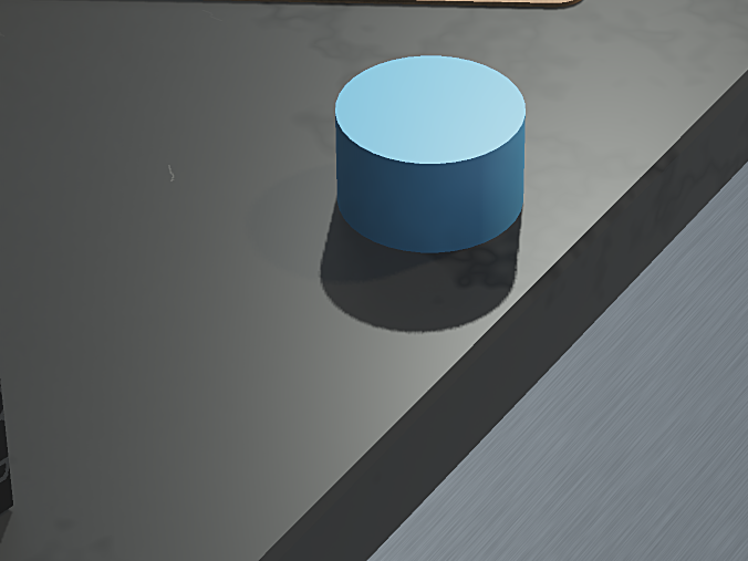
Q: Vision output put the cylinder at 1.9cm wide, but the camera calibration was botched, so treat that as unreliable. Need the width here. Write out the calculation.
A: Distance from the camera: about 68.5 cm
Opposite edges: (336, 153), (523, 153)
Apparent span = 523 - 336 = 187 px
Focal length: about 3050 px
True span = distance from the camera * apparent span / focal length = 68.5 * 187 / 3050 = 4.2 cm
